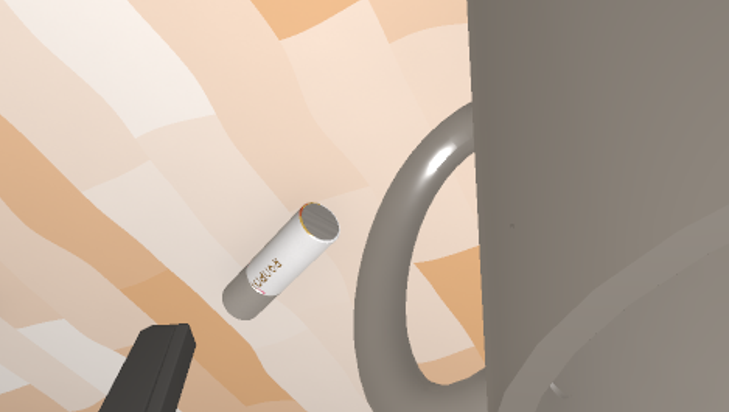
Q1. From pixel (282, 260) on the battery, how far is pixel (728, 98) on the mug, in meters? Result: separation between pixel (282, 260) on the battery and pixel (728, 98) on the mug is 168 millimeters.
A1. 0.168 m

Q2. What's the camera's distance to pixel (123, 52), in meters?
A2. about 0.169 m

